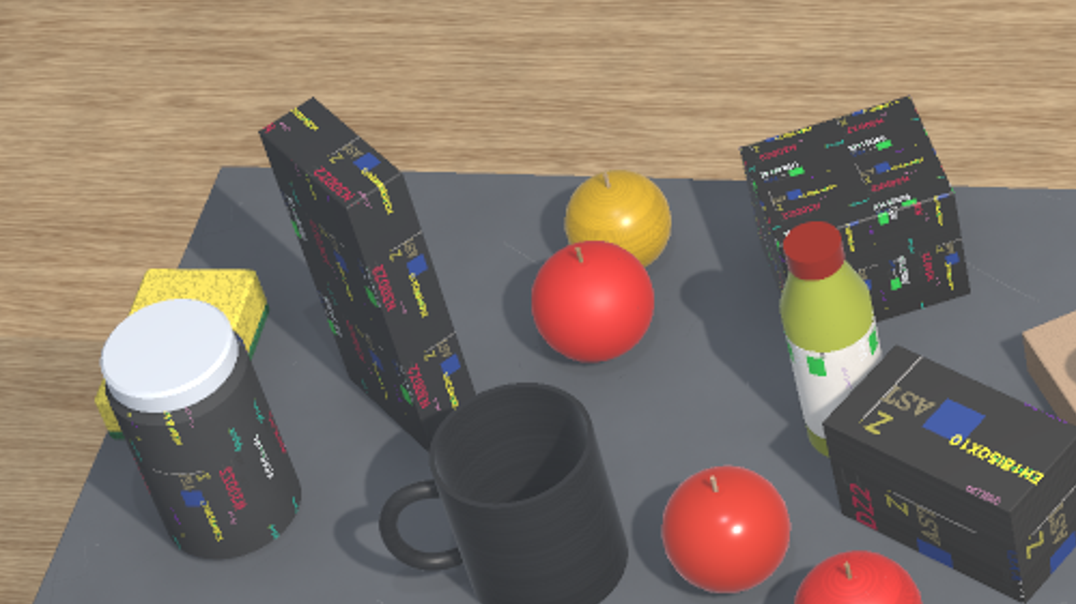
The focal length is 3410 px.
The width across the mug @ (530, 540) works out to 0.4 feet.
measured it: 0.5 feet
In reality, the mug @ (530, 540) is 0.5 feet wide.
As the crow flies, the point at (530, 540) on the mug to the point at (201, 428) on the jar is 0.8 feet.
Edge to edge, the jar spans 0.3 feet.
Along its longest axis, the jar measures 0.6 feet.
